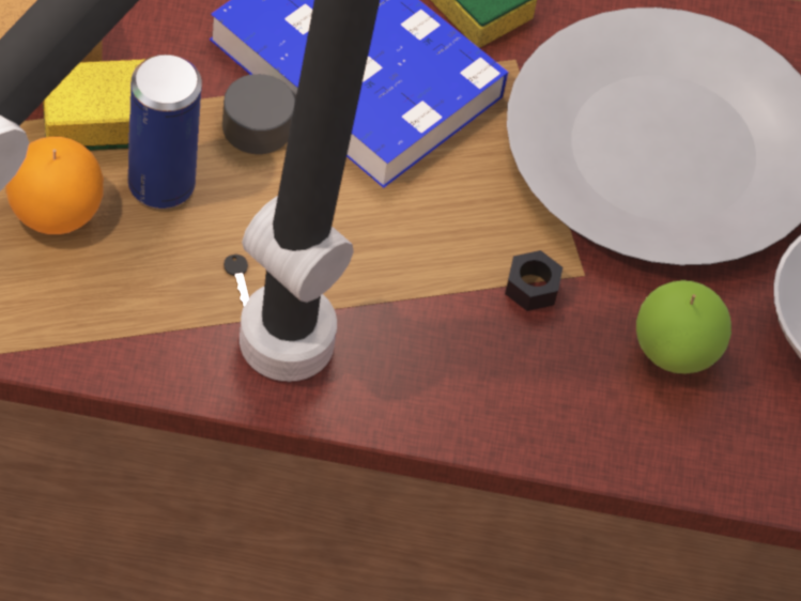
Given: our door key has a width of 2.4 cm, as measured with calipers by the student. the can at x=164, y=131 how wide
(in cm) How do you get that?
Depth ≈ 210.4 cm
Endpoints: (130, 130), (198, 133)
Apparent size = sqrt((198 - 130)^2 + (133 - 130)^2) = 68 px
Focal length ≈ 2800 px
Physical size = depth * apparent size / focal length = 210.4 * 68 / 2800 = 5.1 cm
